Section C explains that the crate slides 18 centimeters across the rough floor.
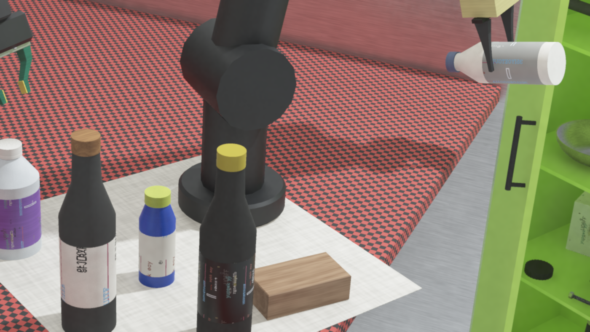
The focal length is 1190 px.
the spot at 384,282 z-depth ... 144 centimeters.
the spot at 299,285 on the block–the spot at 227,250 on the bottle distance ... 16 centimeters.
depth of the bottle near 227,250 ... 123 centimeters.
